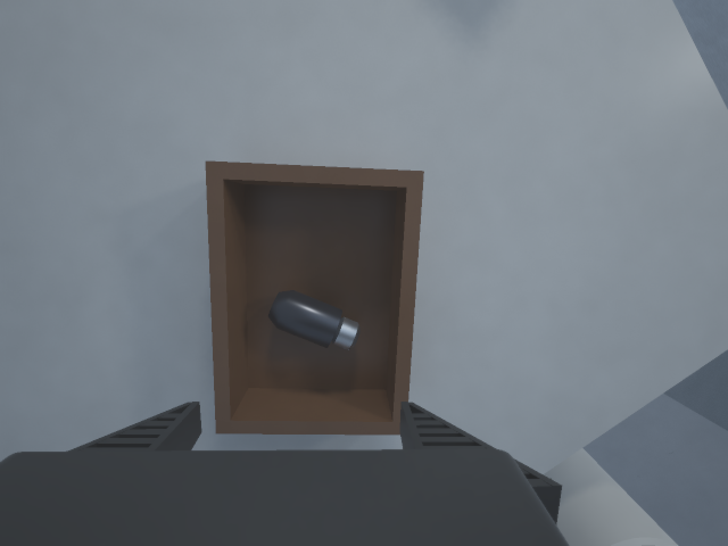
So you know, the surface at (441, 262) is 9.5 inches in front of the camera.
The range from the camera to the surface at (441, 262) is 9.5 inches.
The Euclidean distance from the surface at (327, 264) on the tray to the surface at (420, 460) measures 6.6 inches.
